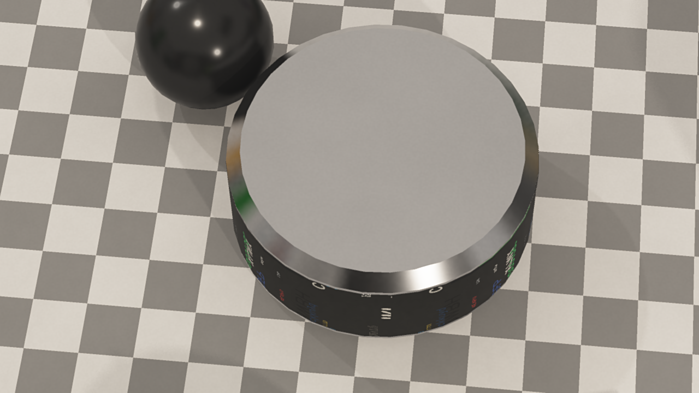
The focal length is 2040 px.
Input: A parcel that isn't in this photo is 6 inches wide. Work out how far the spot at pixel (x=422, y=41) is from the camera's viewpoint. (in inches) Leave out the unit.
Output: 22
